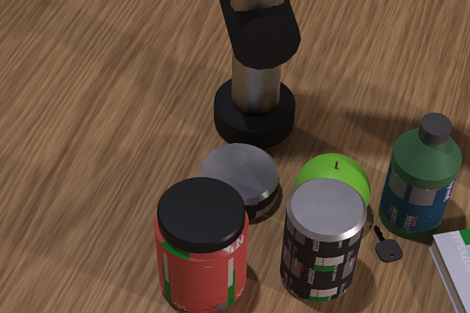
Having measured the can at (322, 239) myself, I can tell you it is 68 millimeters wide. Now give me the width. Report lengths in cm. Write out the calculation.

Real span = 6.8 cm (from the question)
There's nothing to calculate: the width is 6.8 cm.
